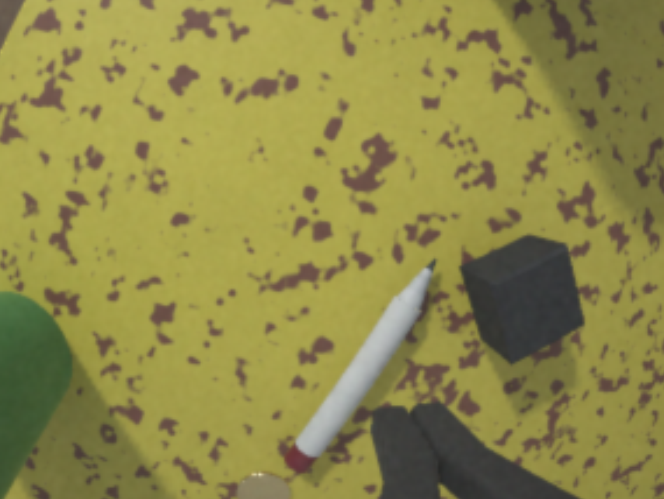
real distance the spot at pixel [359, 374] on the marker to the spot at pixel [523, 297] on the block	2.5 inches
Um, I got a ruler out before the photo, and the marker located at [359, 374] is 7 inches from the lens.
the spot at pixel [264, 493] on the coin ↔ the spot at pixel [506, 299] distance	5 inches
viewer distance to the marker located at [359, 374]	7 inches
